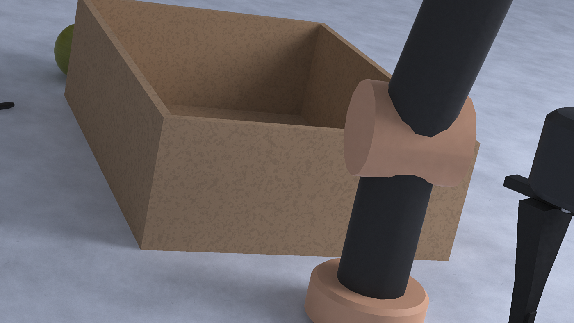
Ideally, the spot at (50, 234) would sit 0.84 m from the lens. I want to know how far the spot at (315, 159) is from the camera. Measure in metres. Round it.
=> 1.01 m
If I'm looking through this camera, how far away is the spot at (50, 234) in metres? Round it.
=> 0.98 m
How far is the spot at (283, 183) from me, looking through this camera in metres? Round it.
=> 1.01 m
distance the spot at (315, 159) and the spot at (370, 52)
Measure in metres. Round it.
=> 0.85 m
